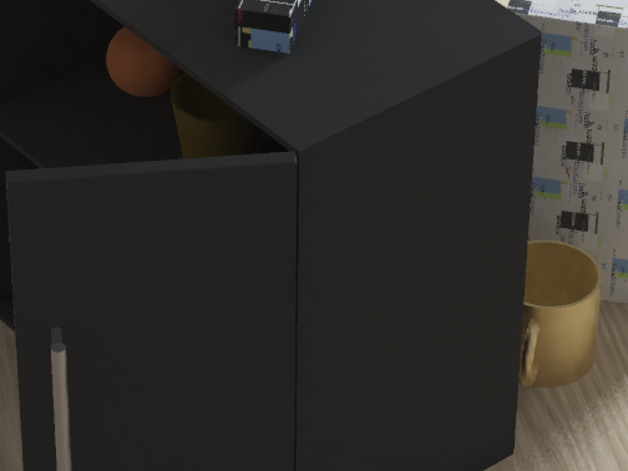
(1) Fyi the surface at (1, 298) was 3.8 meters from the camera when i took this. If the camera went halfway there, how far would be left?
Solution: 1.9 meters
